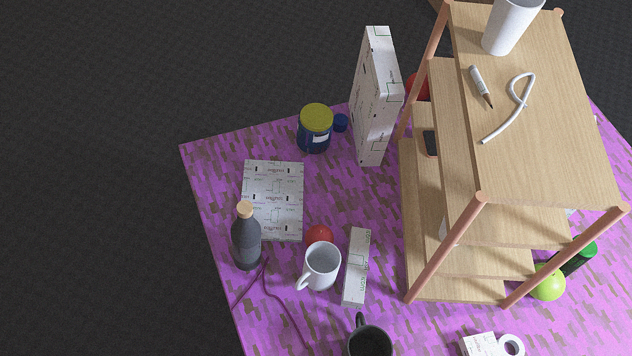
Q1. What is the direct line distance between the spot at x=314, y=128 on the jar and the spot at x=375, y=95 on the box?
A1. 0.178 metres

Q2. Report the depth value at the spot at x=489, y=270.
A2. 1.001 metres

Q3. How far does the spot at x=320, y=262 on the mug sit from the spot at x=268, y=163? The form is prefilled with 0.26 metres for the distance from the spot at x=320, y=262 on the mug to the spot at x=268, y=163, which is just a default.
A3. 0.282 metres

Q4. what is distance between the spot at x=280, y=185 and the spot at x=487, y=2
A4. 1.522 metres

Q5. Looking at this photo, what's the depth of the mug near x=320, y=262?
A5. 1.146 metres

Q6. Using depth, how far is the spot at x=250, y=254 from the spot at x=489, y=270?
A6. 0.47 metres

